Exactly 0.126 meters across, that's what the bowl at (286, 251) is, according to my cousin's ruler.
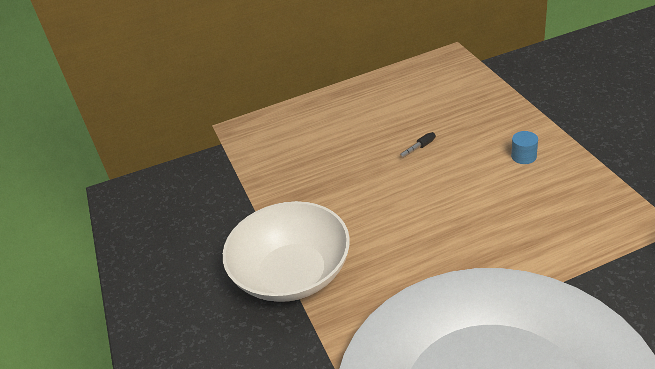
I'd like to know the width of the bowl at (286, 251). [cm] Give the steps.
True size = 12.6 cm (from the question)
No estimate is needed, so the answer is 12.6 cm.
